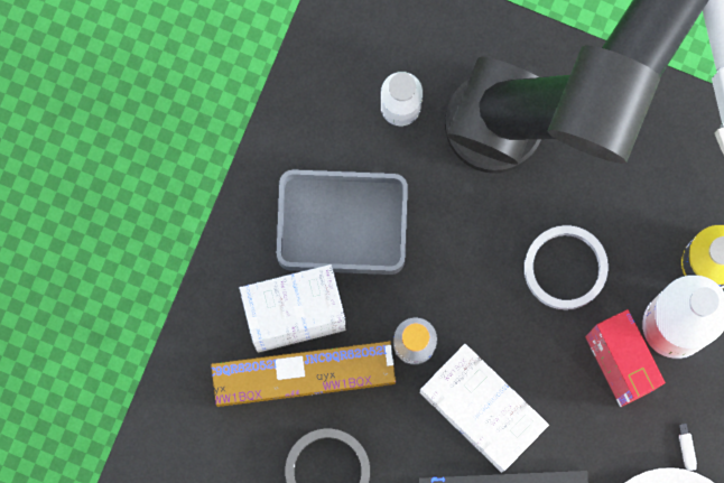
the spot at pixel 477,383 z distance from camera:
3.5 m
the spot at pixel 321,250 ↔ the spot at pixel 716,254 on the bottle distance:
0.5 m
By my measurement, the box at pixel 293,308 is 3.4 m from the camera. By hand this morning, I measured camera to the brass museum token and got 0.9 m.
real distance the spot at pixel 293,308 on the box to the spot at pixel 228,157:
1 m
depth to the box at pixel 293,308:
3.4 m
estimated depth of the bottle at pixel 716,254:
3.4 m
